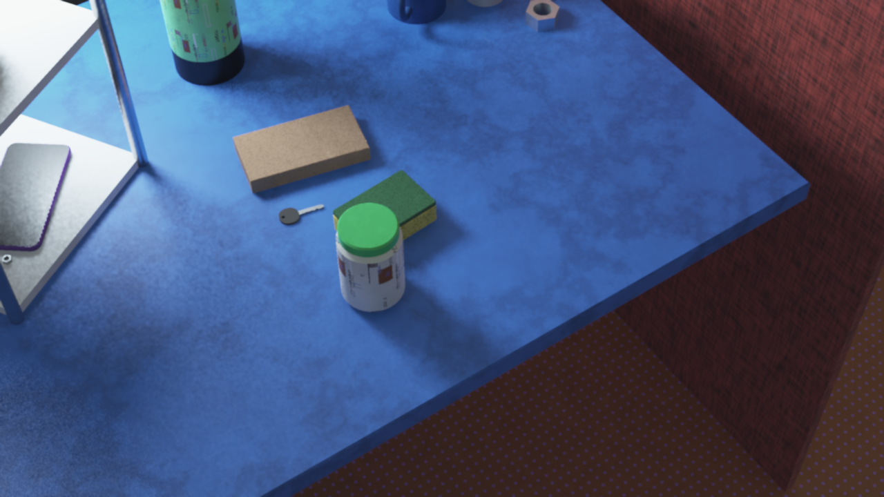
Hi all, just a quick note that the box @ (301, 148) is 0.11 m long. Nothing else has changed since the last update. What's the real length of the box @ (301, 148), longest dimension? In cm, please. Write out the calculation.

True size ≈ 11.0 cm, as given
So the length is 11.0 cm.
